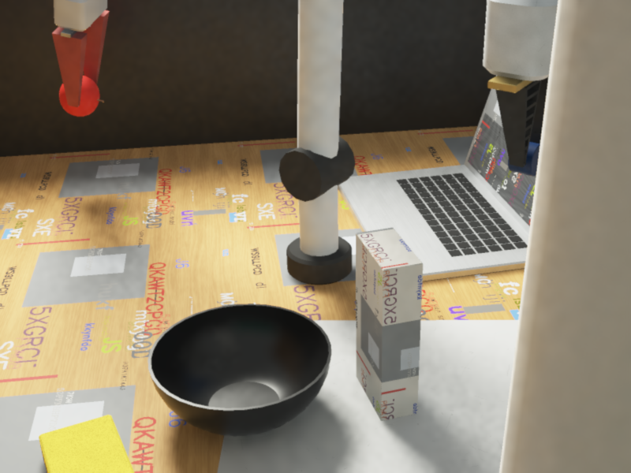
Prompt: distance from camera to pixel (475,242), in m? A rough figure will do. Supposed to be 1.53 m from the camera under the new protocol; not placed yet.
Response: Close to 1.21 m.

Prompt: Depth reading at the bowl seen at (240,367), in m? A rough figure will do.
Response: That's 0.97 m.

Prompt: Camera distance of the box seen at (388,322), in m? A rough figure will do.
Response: Around 0.84 m.

